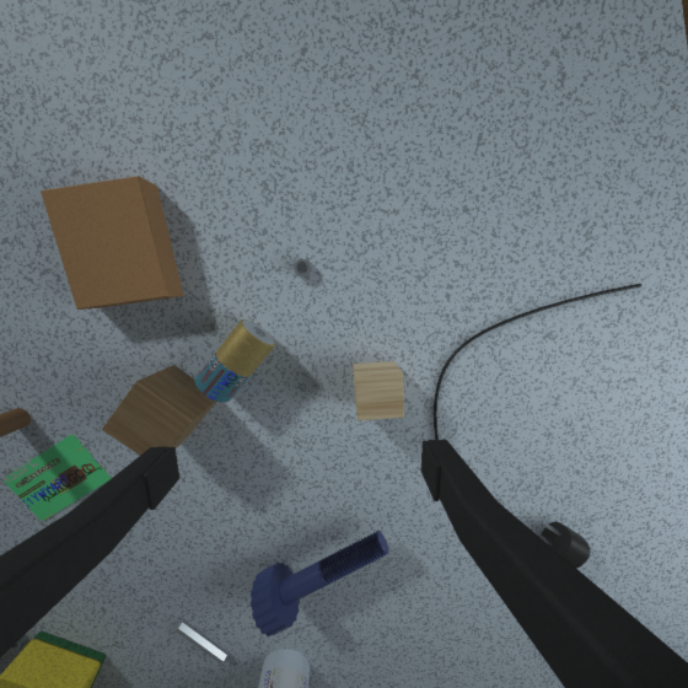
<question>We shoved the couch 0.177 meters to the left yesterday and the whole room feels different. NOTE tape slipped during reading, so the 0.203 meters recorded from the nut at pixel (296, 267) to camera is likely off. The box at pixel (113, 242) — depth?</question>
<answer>0.21 meters</answer>
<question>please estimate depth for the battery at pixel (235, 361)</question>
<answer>0.215 meters</answer>
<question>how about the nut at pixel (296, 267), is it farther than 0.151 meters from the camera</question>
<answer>Yes</answer>
